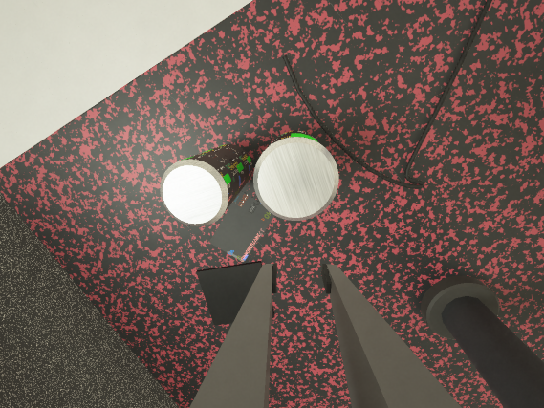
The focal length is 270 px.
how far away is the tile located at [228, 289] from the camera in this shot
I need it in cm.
It's roughly 37.9 cm from the lens.

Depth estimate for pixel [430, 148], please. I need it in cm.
Approximately 30.7 cm.

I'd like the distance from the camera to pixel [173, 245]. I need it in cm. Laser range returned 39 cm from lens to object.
It's 39 cm away.

